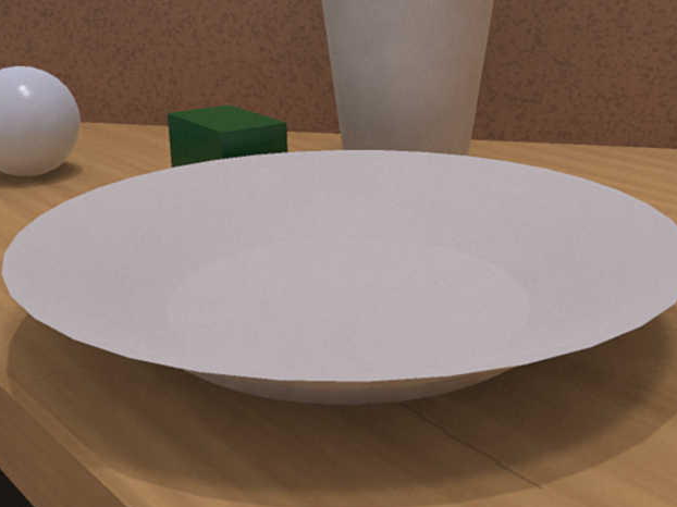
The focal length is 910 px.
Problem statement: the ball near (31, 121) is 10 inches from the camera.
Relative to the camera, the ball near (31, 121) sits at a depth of 10 inches.
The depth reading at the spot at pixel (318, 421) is 5 inches.
